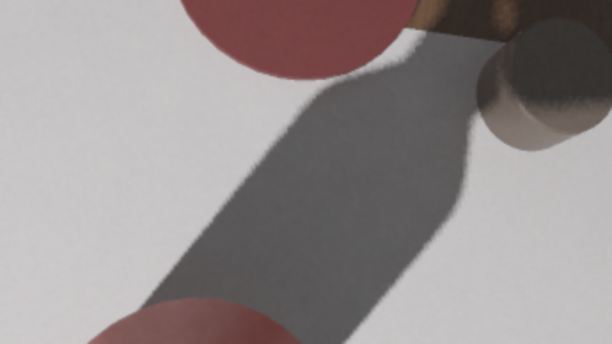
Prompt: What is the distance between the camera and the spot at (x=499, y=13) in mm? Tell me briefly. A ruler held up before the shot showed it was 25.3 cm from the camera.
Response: 253 mm.

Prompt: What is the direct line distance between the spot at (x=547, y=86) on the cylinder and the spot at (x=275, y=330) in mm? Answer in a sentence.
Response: I get 119 mm.

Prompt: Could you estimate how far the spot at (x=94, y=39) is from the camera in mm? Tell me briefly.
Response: 233 mm from the camera.

